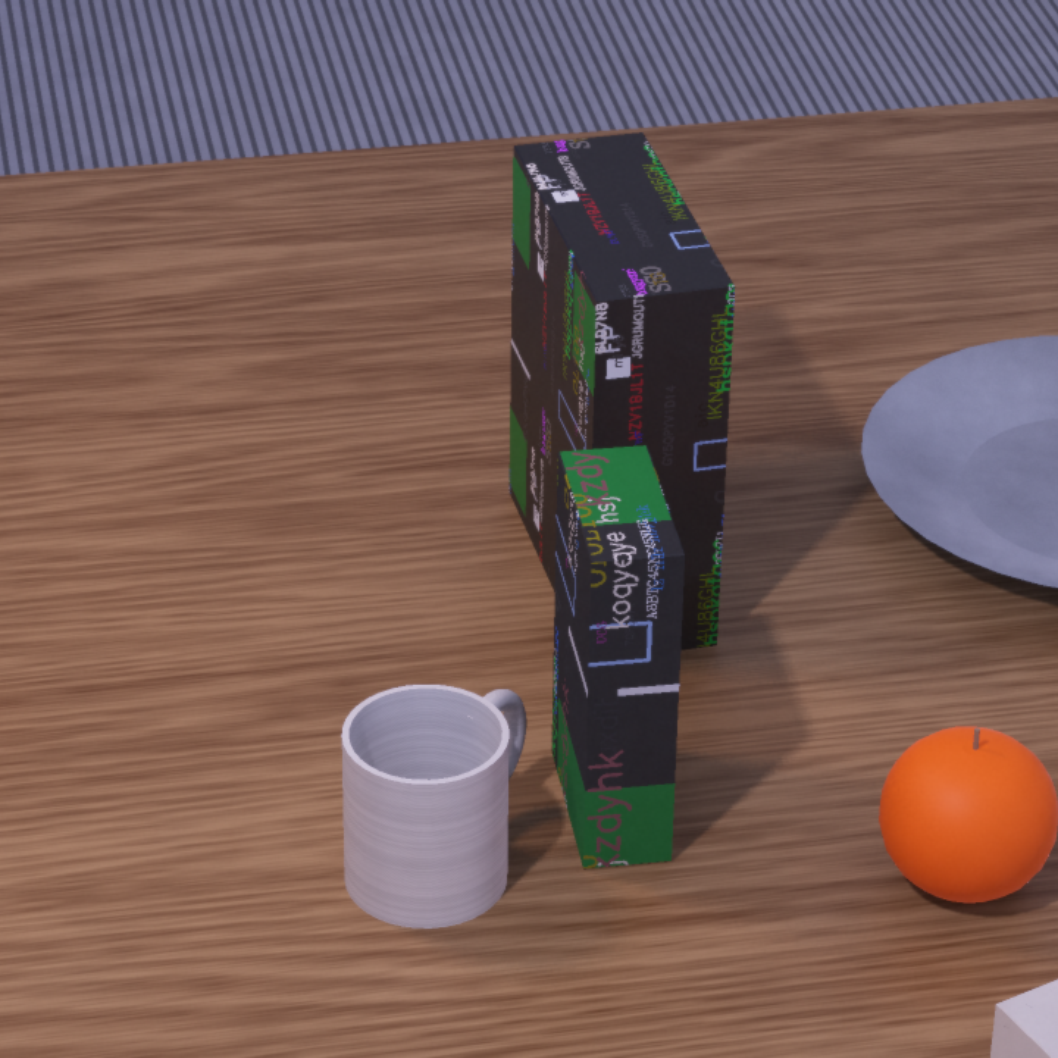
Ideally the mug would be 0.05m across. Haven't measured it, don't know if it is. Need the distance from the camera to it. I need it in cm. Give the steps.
True size ≈ 7.1 cm
Opposite edges: (343, 806), (507, 806)
Apparent size = 507 - 343 = 164 px
Focal length ≈ 3660 px
Depth = focal length * true size / apparent size = 3660 * 7.1 / 164 = 158.5 cm
